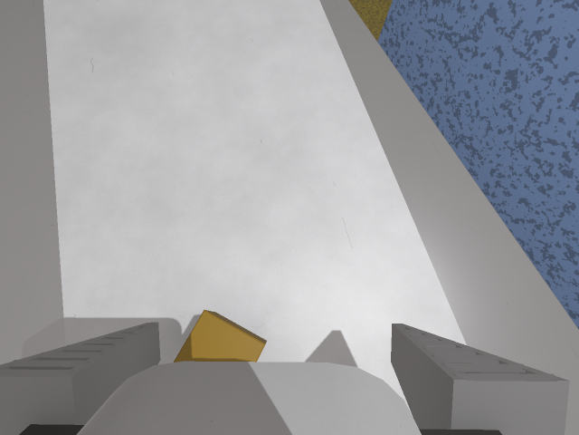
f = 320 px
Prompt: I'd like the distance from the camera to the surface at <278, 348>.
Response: Approx. 19.1 cm

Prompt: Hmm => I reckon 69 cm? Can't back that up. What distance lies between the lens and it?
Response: Approx. 19.1 cm

